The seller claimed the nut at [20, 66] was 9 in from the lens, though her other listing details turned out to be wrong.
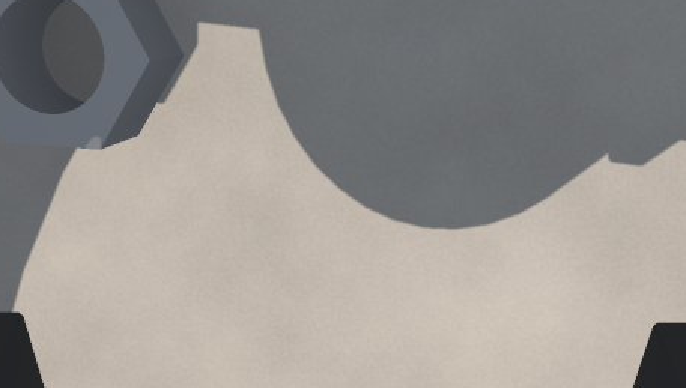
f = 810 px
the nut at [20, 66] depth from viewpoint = 7 in
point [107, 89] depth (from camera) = 7 in
